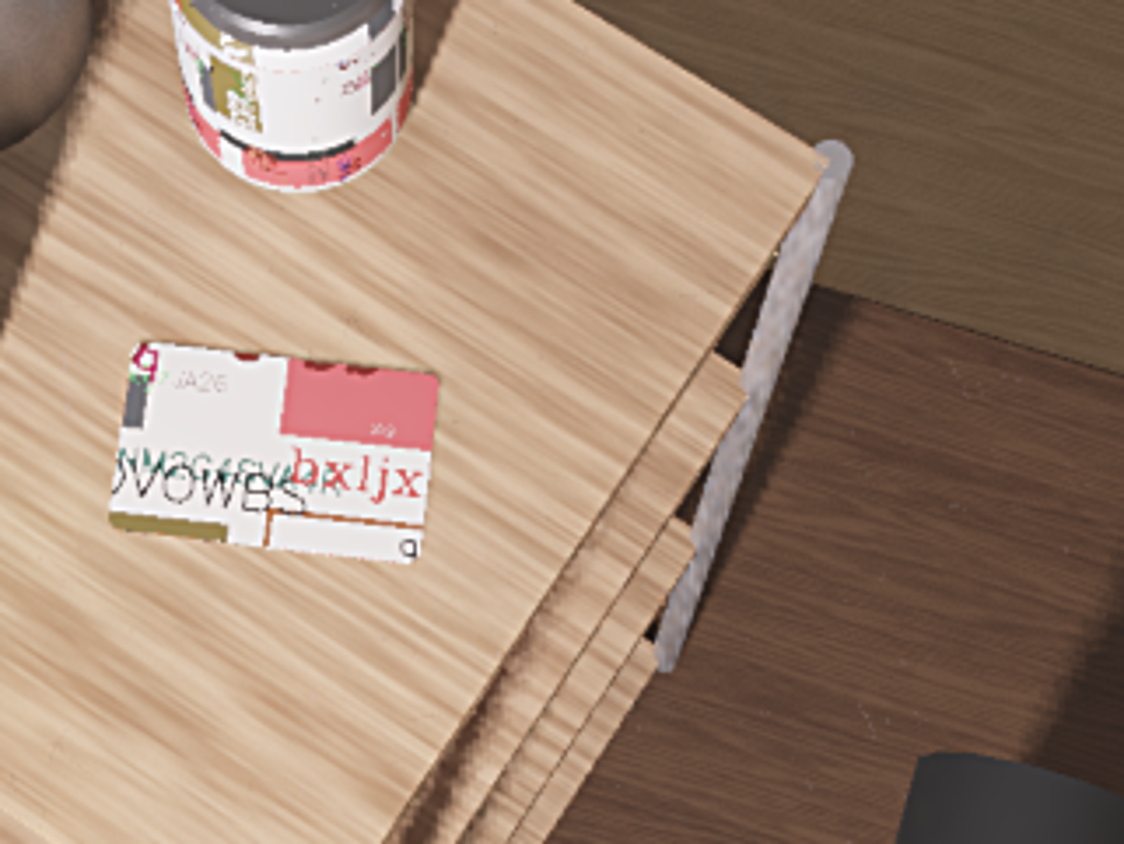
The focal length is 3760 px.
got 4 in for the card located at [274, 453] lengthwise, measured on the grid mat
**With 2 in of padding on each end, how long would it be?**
It works out to 8 in.

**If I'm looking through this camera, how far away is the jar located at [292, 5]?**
Depth: 44 in.

